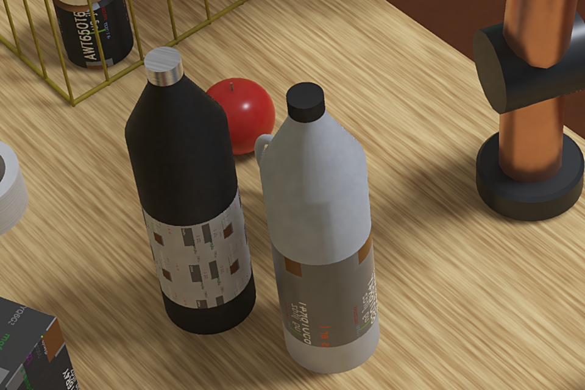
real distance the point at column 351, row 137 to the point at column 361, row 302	0.6 ft
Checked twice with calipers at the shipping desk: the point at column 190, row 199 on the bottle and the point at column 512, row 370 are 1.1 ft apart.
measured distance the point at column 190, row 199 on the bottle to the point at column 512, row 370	1.1 ft
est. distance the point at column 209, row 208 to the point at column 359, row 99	1.2 ft
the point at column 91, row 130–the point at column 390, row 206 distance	1.1 ft
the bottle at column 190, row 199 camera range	4.5 ft
